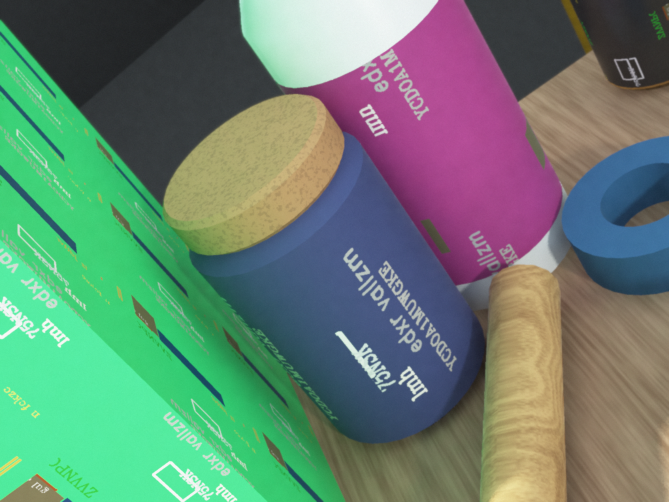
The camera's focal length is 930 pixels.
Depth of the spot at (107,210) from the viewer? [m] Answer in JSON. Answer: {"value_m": 0.288}
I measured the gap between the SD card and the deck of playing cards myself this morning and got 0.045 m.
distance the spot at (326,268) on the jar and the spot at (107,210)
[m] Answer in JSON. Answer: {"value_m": 0.07}
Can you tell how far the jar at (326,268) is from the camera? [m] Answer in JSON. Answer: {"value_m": 0.282}
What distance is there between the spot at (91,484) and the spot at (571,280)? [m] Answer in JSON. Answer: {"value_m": 0.198}
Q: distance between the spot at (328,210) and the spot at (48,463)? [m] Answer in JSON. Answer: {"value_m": 0.11}
